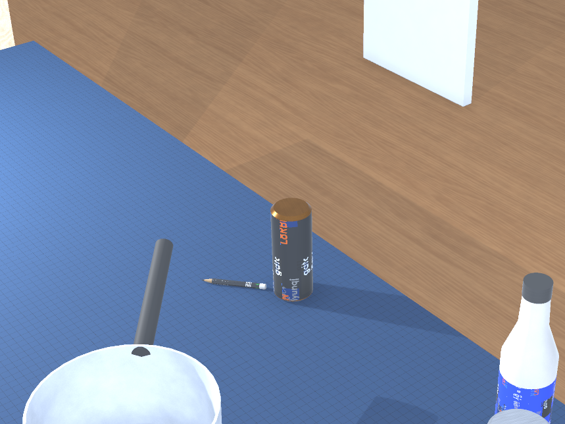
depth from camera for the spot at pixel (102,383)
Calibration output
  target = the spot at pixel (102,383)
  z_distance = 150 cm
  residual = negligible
150 cm
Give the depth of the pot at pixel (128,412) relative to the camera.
~153.6 cm
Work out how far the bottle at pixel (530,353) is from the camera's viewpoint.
~136.3 cm
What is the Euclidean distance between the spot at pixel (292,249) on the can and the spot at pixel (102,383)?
~38 cm
